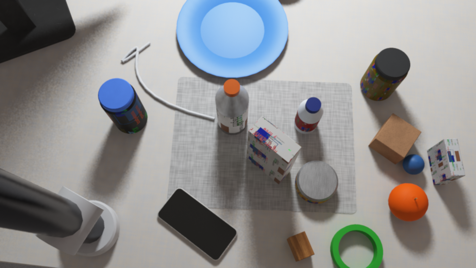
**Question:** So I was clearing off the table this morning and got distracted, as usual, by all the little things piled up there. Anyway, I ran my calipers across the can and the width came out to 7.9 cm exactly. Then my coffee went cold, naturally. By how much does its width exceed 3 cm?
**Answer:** 4.9 cm

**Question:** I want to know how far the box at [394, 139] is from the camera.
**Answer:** 85.9 cm

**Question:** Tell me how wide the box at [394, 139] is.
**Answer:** 6.7 cm

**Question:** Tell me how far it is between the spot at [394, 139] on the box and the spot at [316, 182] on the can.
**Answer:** 17.4 cm

